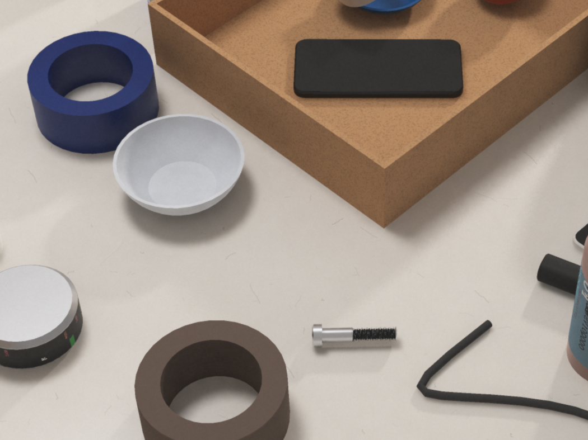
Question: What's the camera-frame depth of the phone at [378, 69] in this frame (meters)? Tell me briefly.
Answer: 1.367 metres or so.

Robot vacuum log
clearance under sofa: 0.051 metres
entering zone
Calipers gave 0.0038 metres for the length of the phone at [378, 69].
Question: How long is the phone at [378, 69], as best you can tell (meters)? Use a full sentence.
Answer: I think there's been a mix-up: it looks like 0.158 metres, not 0.0038 metres.

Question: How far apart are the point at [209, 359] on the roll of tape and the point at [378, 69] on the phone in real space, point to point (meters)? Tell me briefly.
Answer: 0.372 metres

